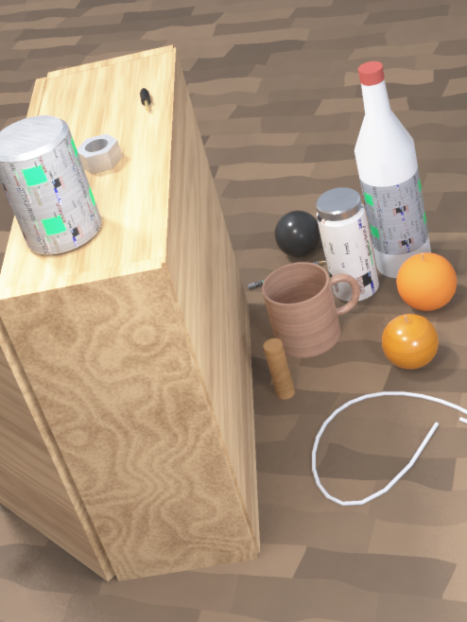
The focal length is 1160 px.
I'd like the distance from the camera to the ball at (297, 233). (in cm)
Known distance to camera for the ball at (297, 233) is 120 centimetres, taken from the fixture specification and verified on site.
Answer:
Depth: 120 centimetres.
